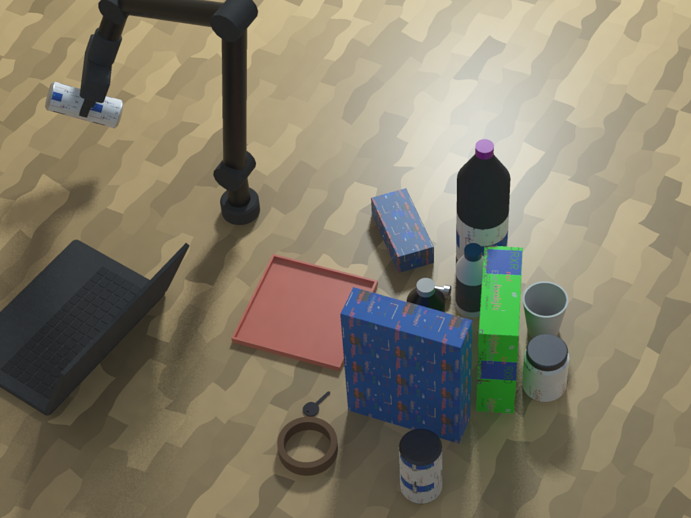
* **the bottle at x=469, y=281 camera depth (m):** 2.68
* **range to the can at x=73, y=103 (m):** 2.9
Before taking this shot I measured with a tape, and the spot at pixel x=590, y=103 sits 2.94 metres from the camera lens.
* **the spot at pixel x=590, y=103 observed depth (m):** 2.94
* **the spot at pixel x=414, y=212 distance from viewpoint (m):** 2.74
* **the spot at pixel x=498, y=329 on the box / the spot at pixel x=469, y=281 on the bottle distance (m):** 0.21
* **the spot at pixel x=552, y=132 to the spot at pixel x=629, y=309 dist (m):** 0.41
